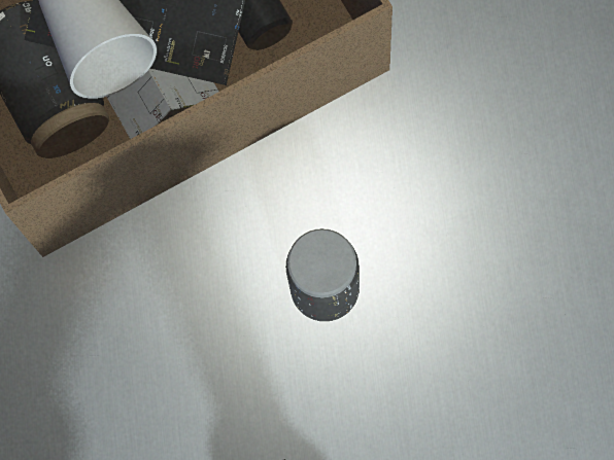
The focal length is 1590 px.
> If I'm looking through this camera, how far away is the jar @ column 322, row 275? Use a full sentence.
The z-distance from the camera to the jar @ column 322, row 275 is 1.46 metres.
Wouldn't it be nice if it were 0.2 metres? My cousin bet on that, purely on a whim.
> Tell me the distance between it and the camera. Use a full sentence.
Measured from the camera, the jar @ column 322, row 275 is 1.46 metres away.
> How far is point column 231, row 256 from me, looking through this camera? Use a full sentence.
The range from the camera to point column 231, row 256 is 1.59 metres.
